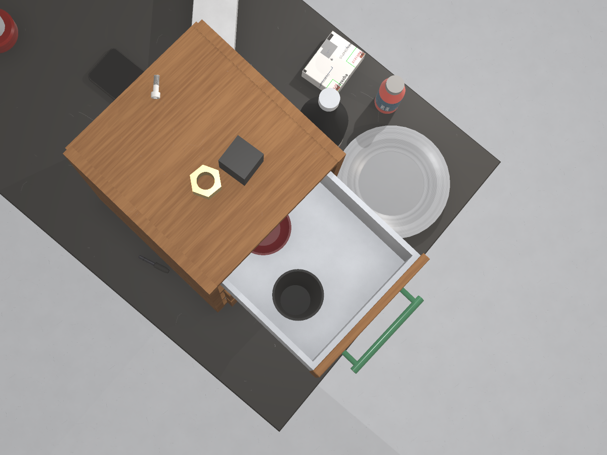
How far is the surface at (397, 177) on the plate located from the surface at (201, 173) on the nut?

0.48 meters

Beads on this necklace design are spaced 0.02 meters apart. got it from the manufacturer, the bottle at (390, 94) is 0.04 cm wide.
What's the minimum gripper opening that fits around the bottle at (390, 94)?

Roughly 0.04 meters. The 0.04 cm figure must have the wrong number or unit.

